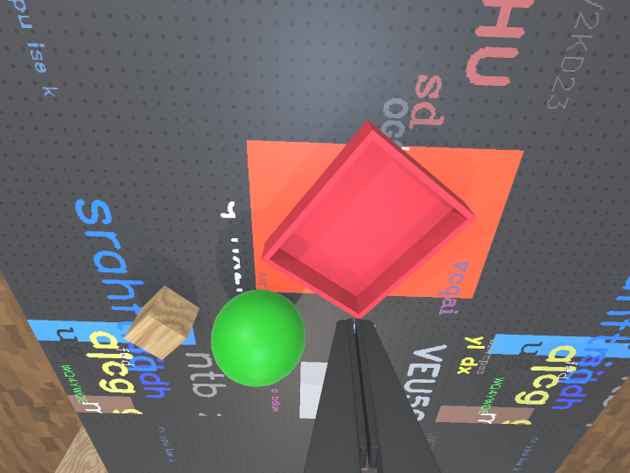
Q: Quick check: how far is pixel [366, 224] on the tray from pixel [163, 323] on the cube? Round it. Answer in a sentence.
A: In the real scene, pixel [366, 224] on the tray and pixel [163, 323] on the cube are separated by 6 inches, point to point.
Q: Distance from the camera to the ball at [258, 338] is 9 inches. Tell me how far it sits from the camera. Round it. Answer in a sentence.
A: In camera coordinates, the ball at [258, 338] has a depth of 9 inches.
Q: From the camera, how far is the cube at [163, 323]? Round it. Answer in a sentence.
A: The camera is separated from the cube at [163, 323] by 10 inches.
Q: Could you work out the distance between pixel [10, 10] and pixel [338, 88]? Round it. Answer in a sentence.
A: A straight line from pixel [10, 10] to pixel [338, 88] would be 7 inches long.
